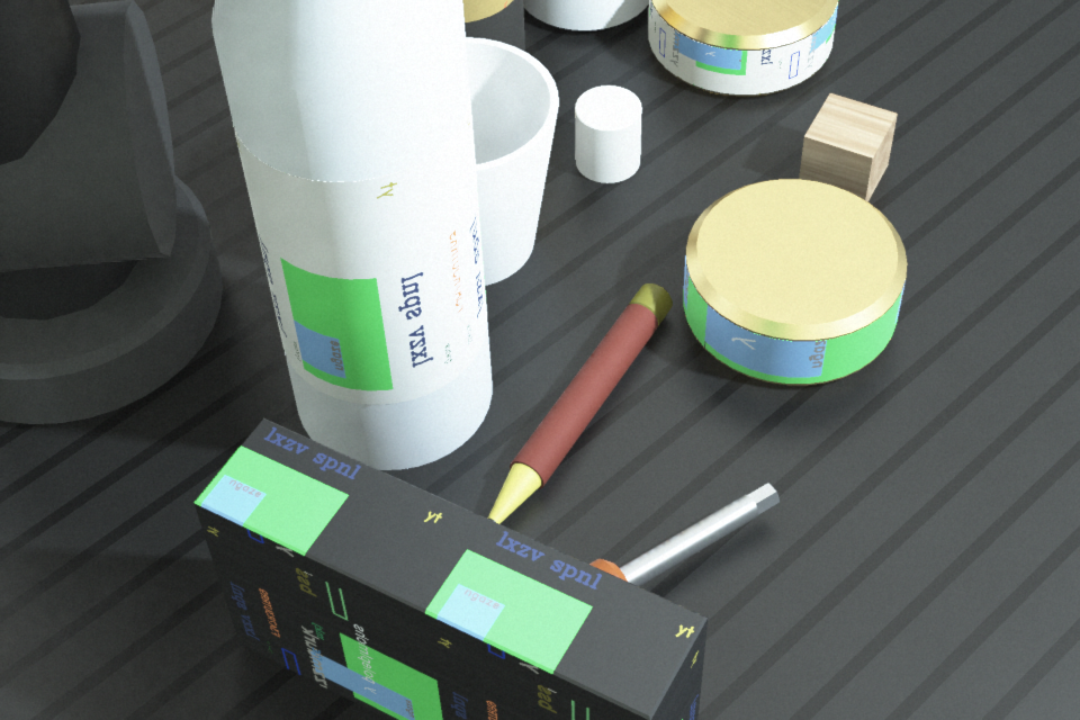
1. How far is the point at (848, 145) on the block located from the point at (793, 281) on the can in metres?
~0.086 m
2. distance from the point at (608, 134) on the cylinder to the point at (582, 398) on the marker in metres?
~0.13 m
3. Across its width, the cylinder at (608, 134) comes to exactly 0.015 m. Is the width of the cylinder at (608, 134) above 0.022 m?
no
